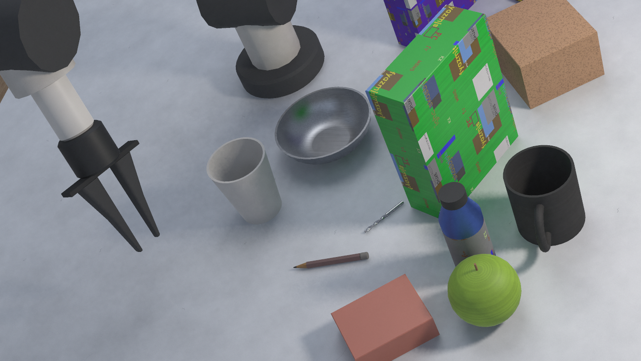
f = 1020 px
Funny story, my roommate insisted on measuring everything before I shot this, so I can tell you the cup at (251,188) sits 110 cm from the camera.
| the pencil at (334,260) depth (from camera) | 107 cm |
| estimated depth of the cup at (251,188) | 110 cm |
